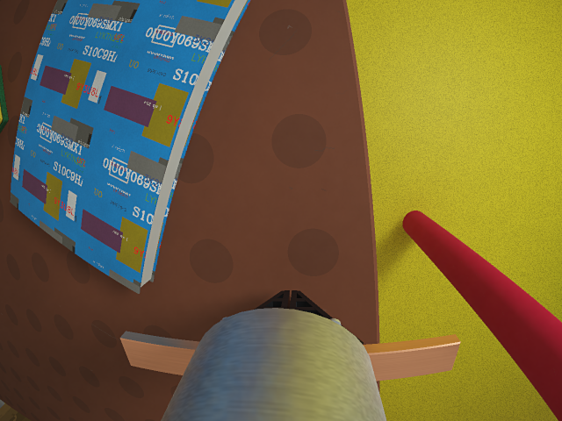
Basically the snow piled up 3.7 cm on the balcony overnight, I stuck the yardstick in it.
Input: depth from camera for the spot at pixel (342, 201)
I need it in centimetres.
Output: I'd say 14.1 cm.
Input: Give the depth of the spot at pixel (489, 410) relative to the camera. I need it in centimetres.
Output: I'd estimate 108.5 cm.
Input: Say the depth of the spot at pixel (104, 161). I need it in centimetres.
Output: Around 13.7 cm.
